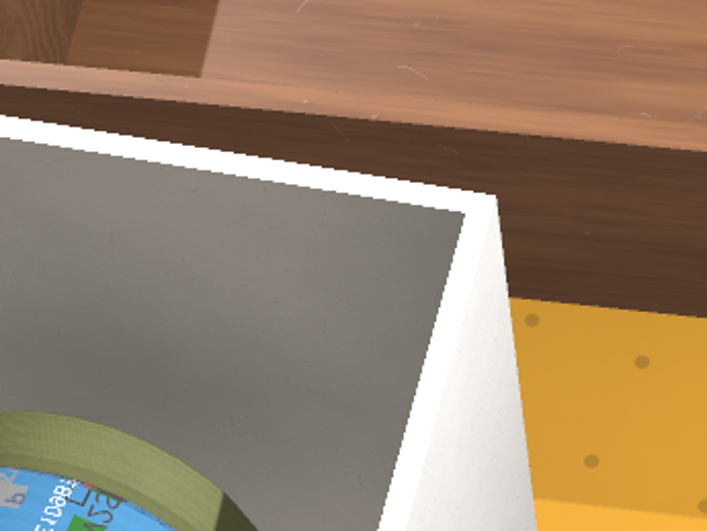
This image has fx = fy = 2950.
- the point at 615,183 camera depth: 685 millimetres.
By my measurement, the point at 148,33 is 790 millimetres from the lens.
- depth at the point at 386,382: 556 millimetres.
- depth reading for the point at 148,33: 790 millimetres.
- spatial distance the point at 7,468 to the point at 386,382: 73 millimetres.
